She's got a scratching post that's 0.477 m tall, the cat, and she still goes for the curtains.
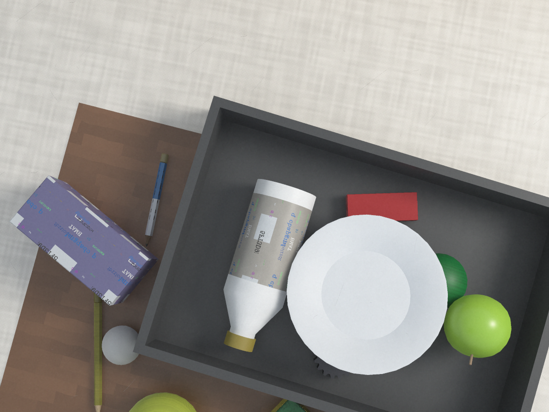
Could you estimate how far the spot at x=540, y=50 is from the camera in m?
0.912
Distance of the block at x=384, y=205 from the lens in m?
0.877
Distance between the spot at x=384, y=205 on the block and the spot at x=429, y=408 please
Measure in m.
0.215
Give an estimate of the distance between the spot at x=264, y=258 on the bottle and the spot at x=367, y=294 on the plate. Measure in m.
0.108
